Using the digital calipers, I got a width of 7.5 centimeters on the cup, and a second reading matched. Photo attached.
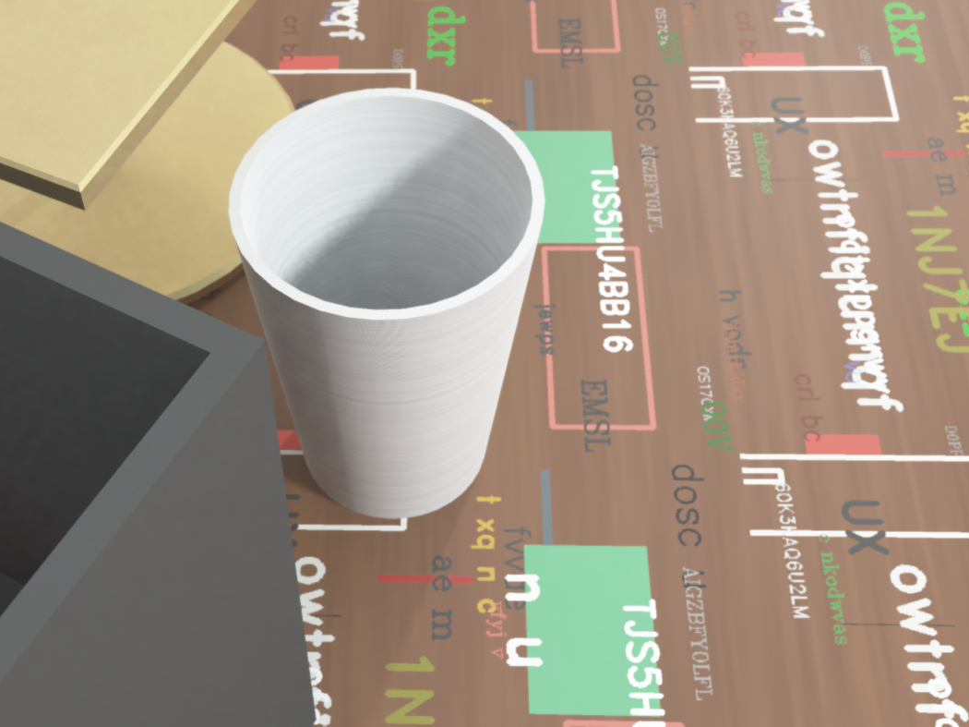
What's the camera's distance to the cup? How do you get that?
Real size ≈ 7.5 cm (your figure)
Endpoints: (243, 265), (514, 332)
Size in pixels = √((514 − 243)² + (332 − 265)²) = 279 px
Focal length ≈ 1590 px
Distance = focal length × real size / size in pixels = 1590 × 7.5 / 279 = 42.7 cm
